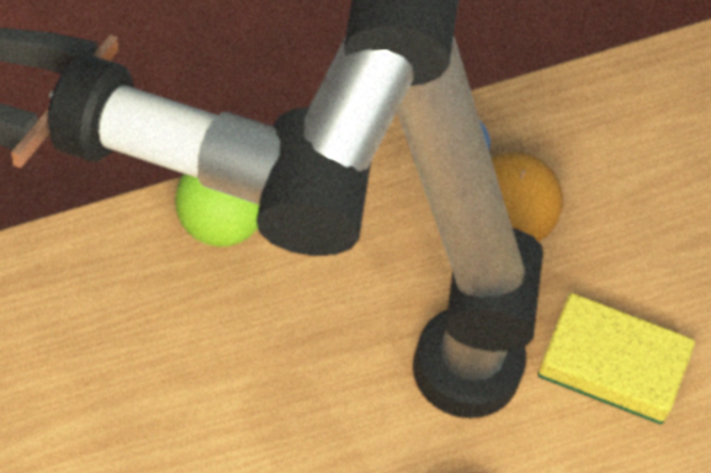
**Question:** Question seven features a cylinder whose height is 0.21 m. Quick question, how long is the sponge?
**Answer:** 0.1 m

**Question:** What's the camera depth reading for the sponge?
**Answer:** 1.89 m

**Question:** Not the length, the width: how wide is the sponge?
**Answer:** 0.07 m

